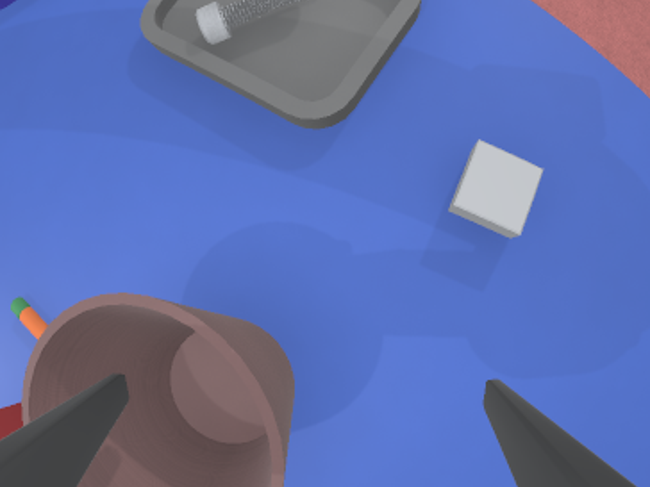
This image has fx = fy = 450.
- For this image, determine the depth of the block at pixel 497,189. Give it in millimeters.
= 162
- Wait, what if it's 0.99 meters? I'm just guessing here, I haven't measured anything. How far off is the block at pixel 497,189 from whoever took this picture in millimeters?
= 162
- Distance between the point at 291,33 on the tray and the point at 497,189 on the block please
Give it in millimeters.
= 114
